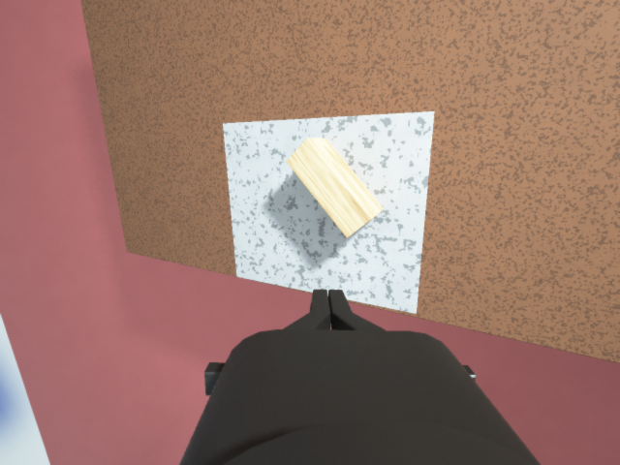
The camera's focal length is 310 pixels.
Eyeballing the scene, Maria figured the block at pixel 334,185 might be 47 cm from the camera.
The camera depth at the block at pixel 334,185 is 38 cm.
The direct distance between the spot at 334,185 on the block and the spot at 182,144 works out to 34 cm.
